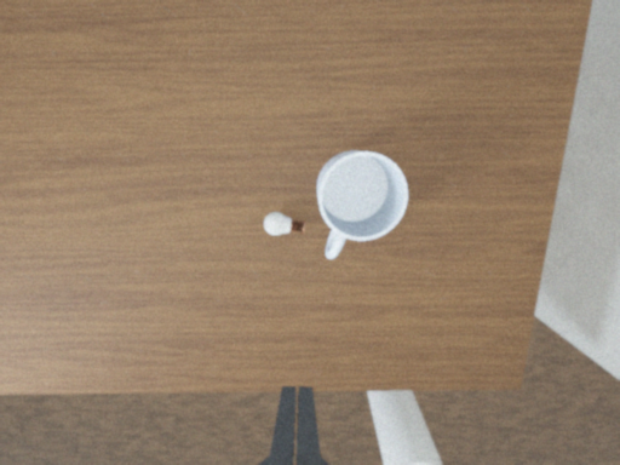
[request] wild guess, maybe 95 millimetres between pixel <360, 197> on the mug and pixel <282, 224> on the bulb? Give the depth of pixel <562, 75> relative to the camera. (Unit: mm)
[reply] 366 millimetres
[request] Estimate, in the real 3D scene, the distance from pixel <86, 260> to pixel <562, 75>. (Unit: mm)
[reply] 614 millimetres
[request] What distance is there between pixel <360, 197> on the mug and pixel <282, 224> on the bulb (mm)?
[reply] 100 millimetres
